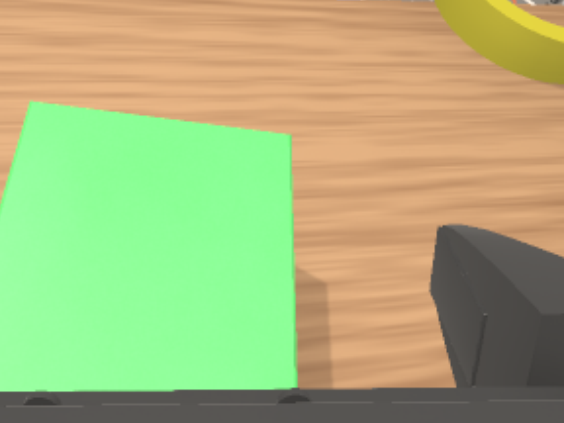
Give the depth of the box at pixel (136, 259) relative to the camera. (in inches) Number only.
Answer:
5.6
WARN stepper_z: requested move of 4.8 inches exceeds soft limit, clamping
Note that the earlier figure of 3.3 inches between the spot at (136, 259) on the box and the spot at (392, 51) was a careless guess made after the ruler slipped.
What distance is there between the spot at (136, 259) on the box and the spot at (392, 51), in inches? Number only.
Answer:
7
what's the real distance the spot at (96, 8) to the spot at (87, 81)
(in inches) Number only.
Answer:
1.5
